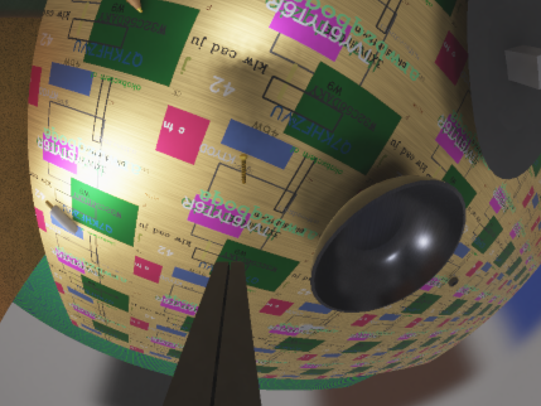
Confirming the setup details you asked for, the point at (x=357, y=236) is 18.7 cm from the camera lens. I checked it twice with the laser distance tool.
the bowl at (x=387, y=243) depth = 19.6 cm
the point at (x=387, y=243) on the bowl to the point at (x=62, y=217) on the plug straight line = 30.3 cm
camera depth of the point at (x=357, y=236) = 18.7 cm
